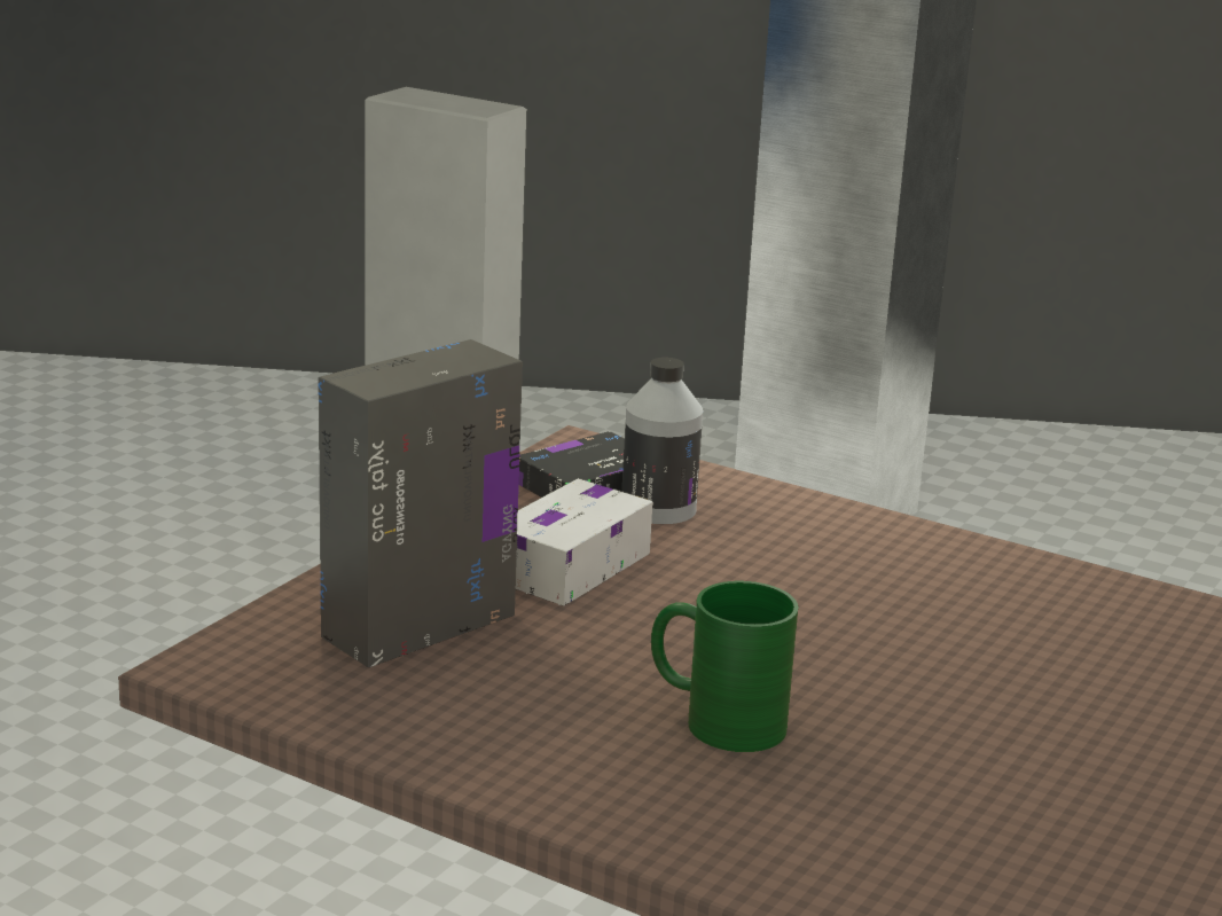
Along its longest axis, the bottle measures 0.15 m.
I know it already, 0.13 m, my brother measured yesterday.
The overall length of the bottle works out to 0.13 m.
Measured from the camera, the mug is 1.21 m away.
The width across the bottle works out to 0.06 m.
